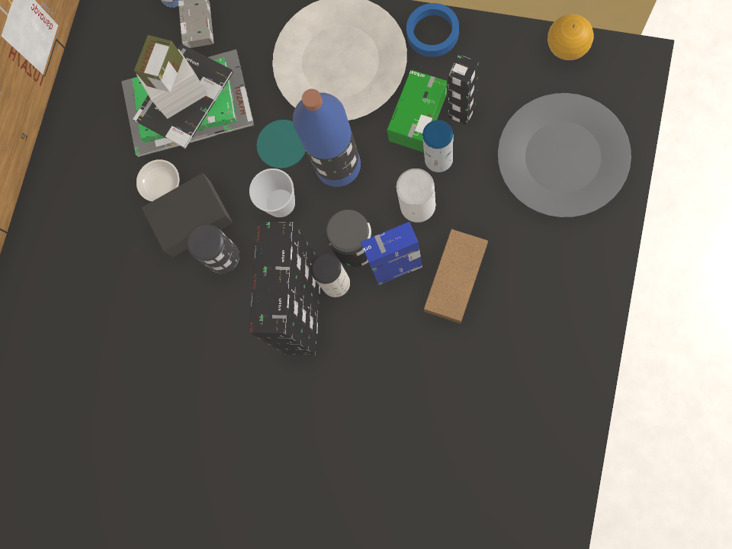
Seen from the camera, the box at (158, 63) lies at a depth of 1.46 m.
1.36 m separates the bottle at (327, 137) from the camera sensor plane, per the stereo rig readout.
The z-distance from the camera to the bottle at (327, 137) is 1.36 m.
